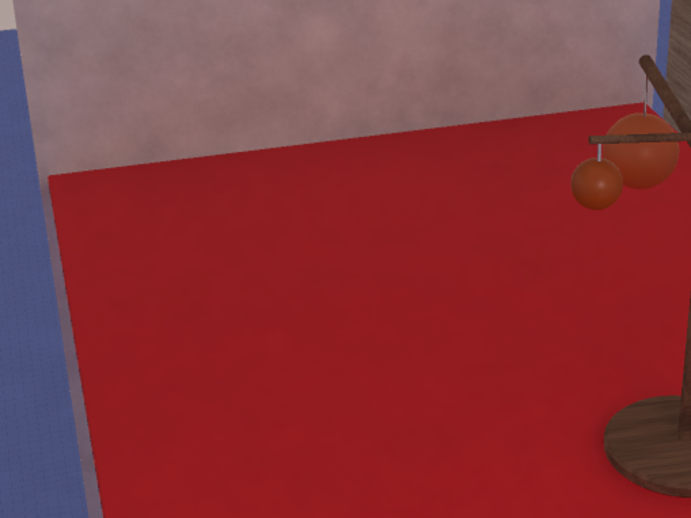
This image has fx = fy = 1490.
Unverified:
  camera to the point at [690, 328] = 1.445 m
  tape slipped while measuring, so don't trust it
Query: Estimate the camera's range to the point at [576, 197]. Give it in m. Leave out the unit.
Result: 1.117
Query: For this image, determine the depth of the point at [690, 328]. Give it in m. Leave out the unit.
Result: 1.192
